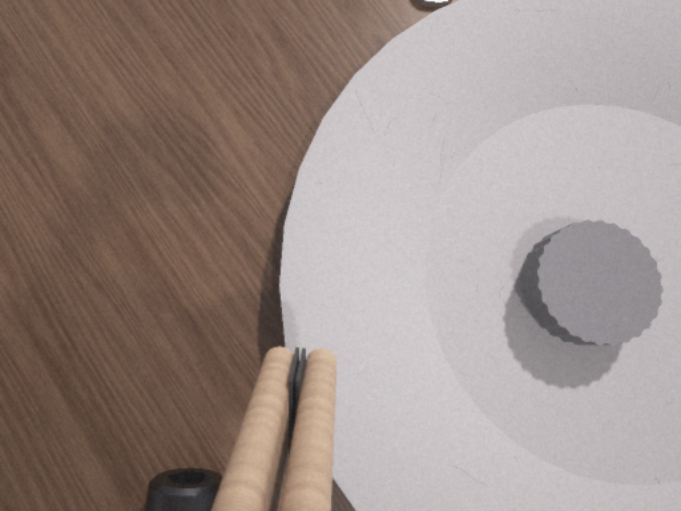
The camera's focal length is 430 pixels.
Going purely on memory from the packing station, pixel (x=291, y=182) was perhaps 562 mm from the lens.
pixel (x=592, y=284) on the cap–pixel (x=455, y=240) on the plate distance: 50 mm
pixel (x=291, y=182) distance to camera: 178 mm
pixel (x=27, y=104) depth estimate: 182 mm
